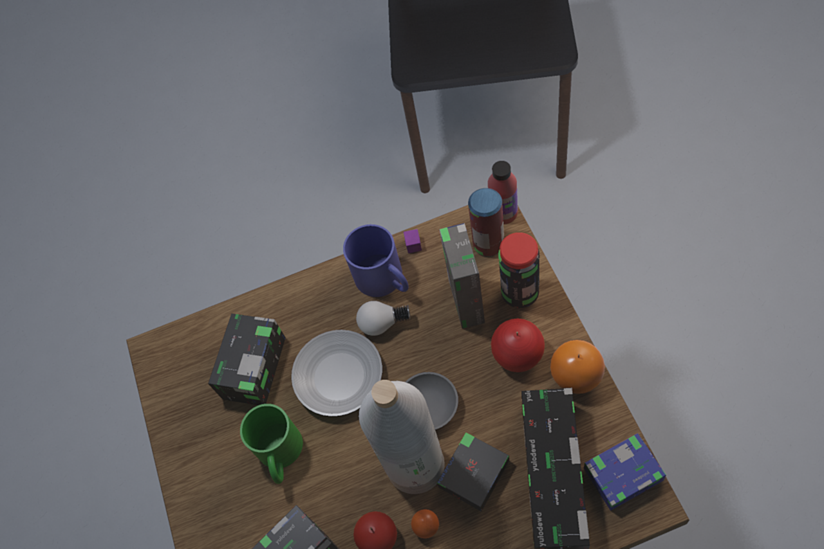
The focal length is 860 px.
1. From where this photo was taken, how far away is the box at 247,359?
Its depth is about 133.3 centimetres.
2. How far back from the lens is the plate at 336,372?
Roughly 137.8 centimetres from the viewpoint.
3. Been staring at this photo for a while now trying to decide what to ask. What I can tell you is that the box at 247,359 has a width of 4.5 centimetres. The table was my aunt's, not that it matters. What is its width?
4.5 centimetres
